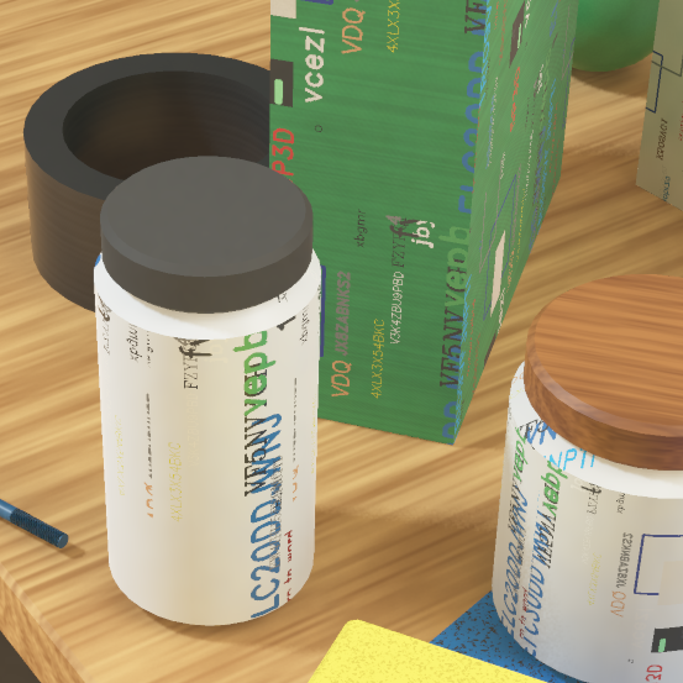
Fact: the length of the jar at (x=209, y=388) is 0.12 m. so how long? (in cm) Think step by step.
Physical size ≈ 12.0 cm (from the question)
So the length is 12.0 cm.
